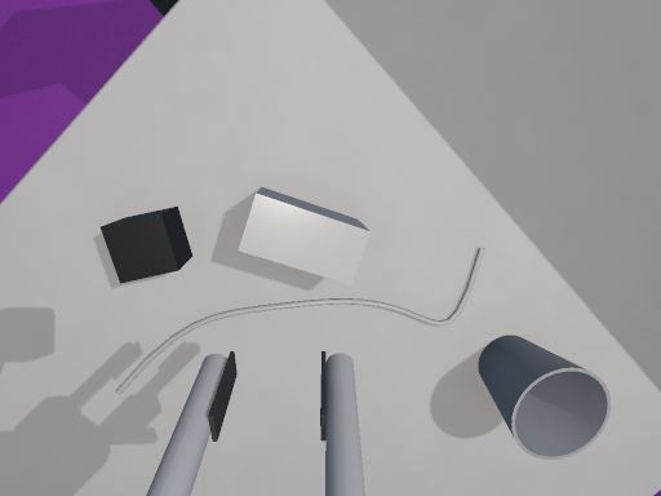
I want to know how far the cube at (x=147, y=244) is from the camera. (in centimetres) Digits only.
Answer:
28.5
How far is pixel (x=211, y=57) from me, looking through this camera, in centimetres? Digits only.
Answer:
30
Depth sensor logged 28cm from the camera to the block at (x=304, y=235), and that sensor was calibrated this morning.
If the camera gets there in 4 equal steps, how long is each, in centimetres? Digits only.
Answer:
7
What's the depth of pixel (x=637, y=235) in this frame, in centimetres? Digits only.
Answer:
37.1
